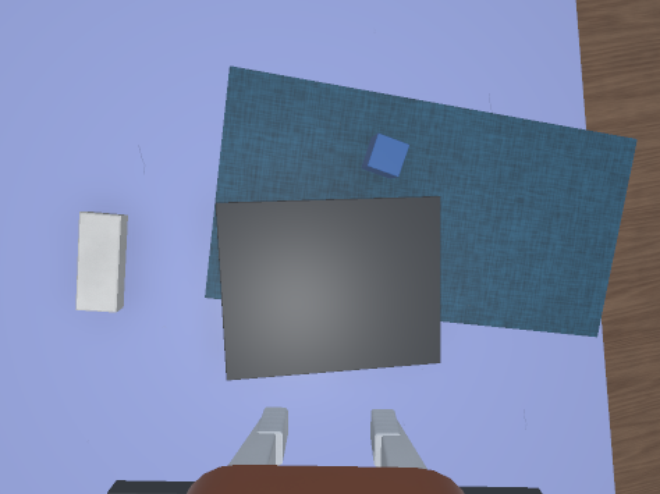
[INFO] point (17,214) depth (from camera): 37.8 cm.
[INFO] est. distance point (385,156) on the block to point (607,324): 112.8 cm.
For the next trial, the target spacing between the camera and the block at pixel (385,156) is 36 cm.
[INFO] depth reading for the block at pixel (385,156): 38.2 cm.
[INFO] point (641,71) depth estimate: 111.9 cm.
